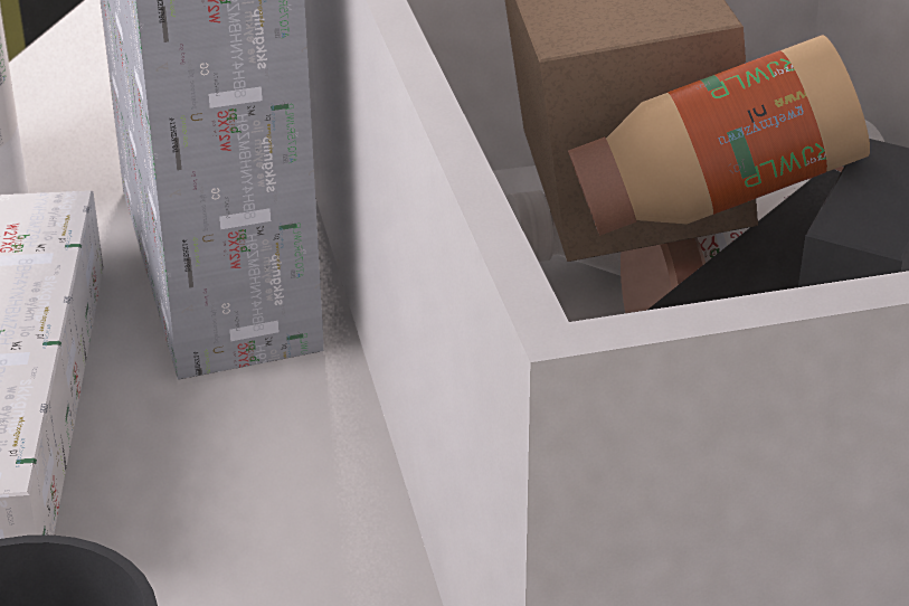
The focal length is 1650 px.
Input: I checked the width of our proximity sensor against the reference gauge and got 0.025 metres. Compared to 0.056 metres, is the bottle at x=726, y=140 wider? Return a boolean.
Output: false
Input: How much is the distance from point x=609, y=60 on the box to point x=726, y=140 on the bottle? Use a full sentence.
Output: Measured in 3D, the distance from point x=609, y=60 on the box to point x=726, y=140 on the bottle is 0.055 metres.
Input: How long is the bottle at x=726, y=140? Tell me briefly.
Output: Along its longest axis, the bottle at x=726, y=140 measures 0.092 metres.
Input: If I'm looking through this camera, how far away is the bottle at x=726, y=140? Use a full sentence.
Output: The camera sees the bottle at x=726, y=140 at a depth of 0.522 metres.
